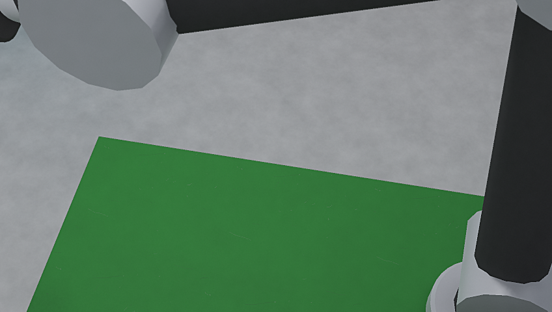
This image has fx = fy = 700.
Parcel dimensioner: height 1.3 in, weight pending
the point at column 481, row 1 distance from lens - 82.5 in
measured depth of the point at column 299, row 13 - 15.9 in
